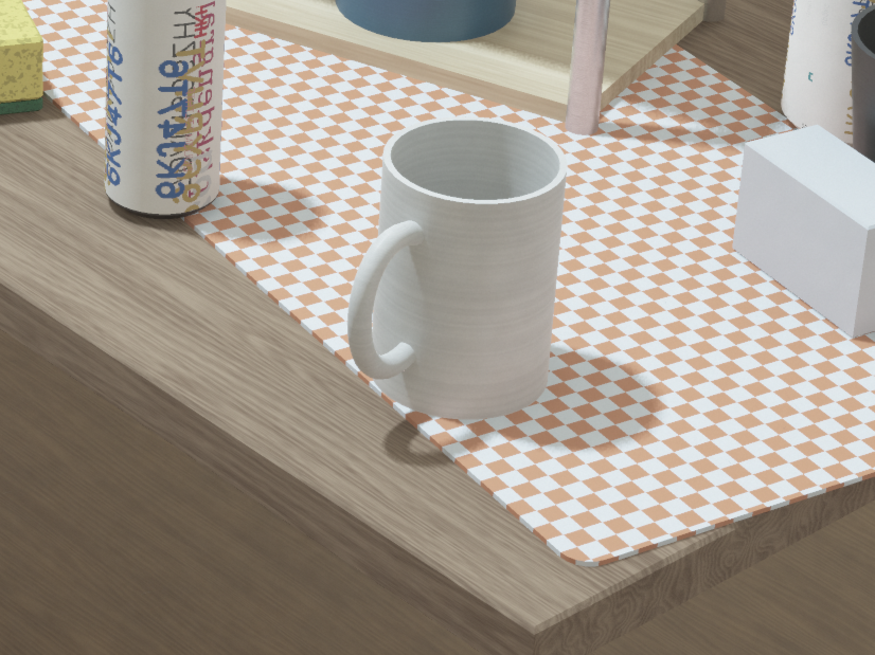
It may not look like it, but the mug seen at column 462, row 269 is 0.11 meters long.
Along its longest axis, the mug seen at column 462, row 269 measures 0.11 meters.
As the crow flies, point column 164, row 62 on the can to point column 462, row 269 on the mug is 0.17 meters.
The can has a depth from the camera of 1.3 meters.
